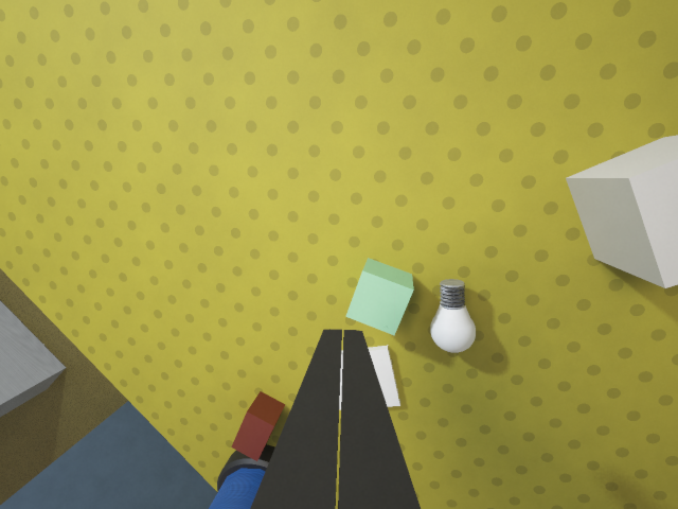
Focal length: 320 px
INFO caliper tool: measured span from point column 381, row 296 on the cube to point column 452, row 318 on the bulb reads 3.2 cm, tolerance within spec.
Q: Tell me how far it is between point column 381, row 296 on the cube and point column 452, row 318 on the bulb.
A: 3.2 cm.
